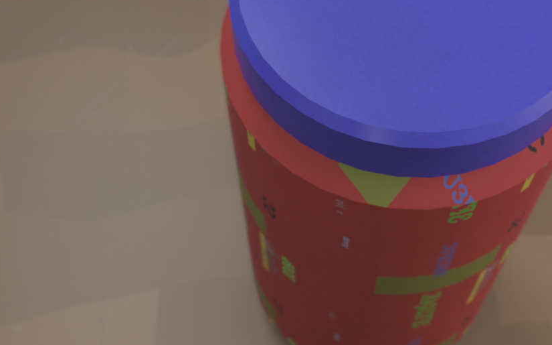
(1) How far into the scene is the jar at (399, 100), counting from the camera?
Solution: 150 mm
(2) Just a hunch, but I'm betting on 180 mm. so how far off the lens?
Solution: 150 mm
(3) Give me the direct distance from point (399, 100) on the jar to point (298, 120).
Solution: 19 mm
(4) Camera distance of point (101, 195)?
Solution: 308 mm
